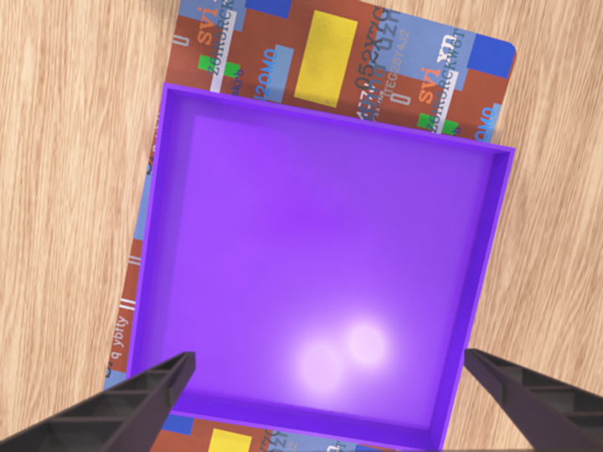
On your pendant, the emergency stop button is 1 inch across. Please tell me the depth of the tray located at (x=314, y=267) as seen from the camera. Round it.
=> Measured from the camera, the tray located at (x=314, y=267) is 12 inches away.
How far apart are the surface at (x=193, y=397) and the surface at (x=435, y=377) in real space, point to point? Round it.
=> The distance from the surface at (x=193, y=397) to the surface at (x=435, y=377) is 9 inches.
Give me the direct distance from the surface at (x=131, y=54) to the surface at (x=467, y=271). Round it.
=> Measured point to point, the surface at (x=131, y=54) and the surface at (x=467, y=271) are 13 inches apart.
